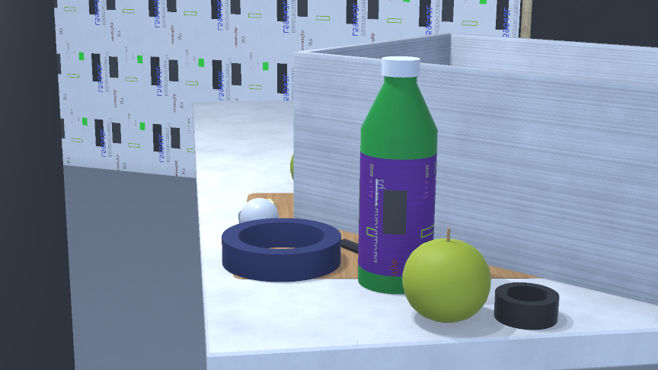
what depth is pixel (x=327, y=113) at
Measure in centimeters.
87 centimetres
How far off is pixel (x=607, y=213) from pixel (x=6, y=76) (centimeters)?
77.1 centimetres
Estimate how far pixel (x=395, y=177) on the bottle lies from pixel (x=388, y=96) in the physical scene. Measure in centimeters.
6.4 centimetres
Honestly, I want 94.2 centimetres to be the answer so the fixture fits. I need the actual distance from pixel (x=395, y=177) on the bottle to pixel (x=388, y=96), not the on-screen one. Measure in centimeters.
6.4 centimetres
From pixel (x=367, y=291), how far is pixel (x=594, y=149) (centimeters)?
21.3 centimetres
